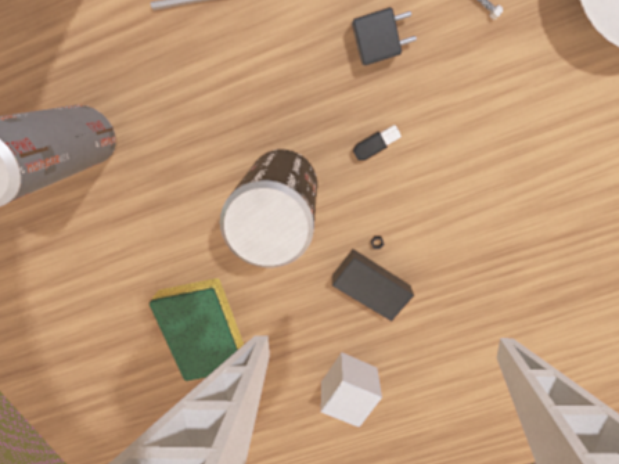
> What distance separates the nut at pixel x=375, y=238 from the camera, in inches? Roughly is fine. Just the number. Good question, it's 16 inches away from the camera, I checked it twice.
16
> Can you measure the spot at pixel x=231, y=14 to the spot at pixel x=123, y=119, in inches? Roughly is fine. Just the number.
5
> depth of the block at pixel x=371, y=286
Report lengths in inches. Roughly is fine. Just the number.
16
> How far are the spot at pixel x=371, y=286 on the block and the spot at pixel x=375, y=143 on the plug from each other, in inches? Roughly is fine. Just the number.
6
